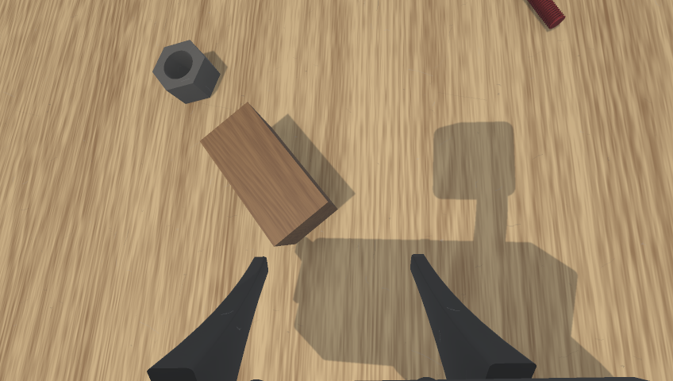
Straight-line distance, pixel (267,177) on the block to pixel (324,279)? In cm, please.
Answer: 6.5 cm.
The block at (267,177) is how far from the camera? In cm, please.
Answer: 11.9 cm.
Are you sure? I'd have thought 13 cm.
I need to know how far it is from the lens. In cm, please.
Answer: 11.9 cm.
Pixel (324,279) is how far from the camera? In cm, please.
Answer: 13.9 cm.
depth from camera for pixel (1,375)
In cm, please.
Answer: 15.7 cm.
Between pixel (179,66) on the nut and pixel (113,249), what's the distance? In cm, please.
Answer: 12.9 cm.
